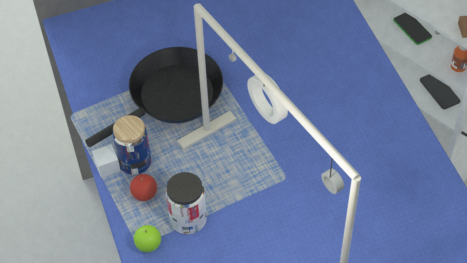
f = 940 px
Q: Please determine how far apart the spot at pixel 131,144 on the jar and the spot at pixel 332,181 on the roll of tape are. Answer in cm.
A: 56cm
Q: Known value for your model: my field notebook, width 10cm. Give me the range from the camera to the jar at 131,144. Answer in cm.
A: 218cm
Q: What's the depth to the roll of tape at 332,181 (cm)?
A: 183cm
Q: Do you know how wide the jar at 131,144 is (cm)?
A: 8cm
